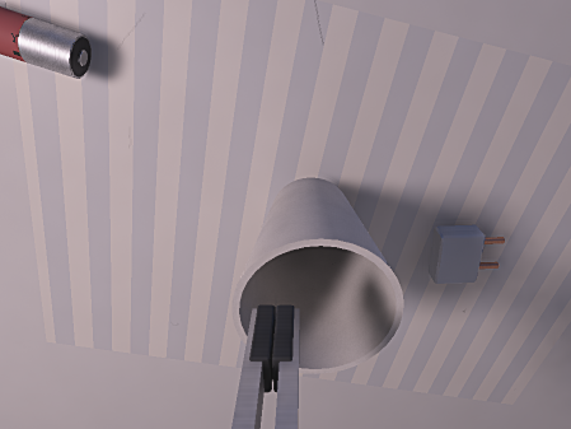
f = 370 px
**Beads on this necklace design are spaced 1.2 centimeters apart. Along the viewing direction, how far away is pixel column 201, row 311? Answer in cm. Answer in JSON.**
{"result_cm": 27.1}

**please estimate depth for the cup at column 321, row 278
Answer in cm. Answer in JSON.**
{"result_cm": 21.5}

